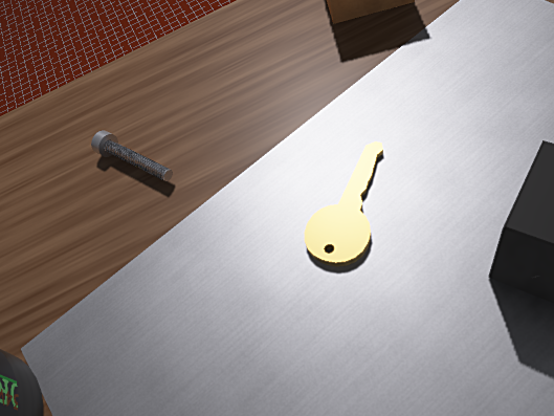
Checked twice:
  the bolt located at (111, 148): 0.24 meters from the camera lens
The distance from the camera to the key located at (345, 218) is 0.198 meters.
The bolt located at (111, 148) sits 0.24 meters from the camera.
